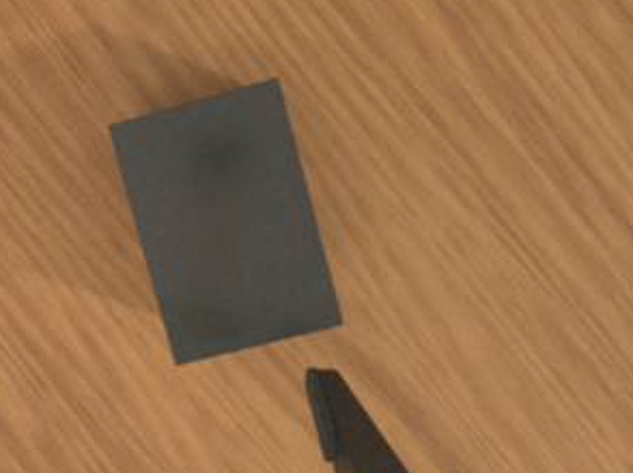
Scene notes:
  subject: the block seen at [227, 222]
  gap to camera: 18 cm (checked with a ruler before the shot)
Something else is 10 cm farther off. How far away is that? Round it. 28 cm
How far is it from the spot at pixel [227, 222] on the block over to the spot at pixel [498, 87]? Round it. ~13 cm
